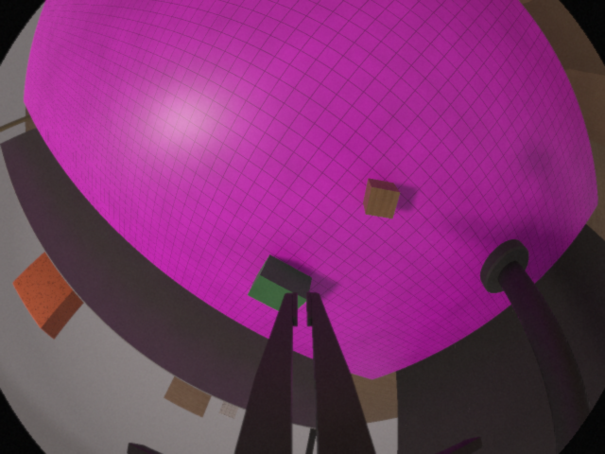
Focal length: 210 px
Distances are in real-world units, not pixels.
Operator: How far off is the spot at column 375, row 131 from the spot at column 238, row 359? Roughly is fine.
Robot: 56cm.
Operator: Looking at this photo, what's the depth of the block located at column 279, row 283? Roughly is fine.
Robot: 25cm.
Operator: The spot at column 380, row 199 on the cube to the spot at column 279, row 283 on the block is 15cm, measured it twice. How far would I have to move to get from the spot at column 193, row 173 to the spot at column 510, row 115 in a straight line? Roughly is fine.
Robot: 38cm.
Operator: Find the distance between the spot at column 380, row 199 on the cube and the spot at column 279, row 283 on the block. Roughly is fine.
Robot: 15cm.
